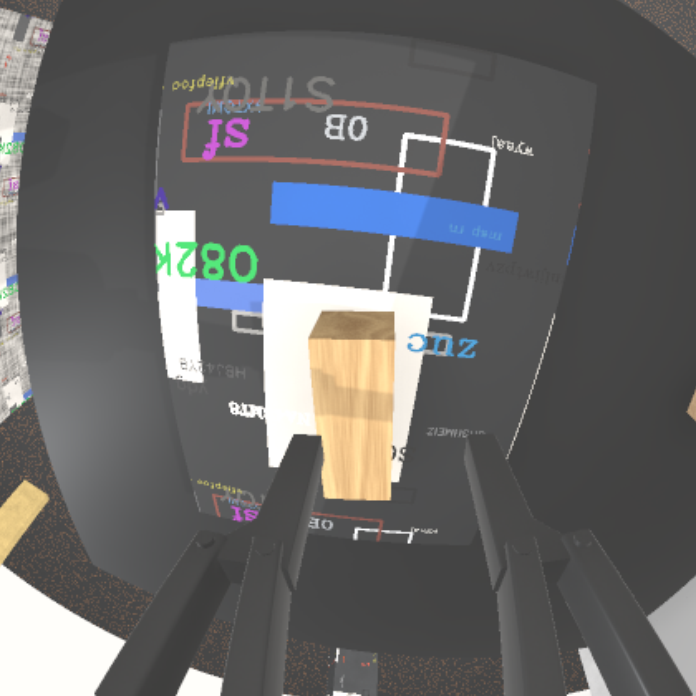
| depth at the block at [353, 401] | 13.2 centimeters |
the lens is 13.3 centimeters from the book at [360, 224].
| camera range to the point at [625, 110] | 10.9 centimeters |
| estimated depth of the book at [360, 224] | 13.3 centimeters |
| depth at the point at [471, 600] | 26.2 centimeters |
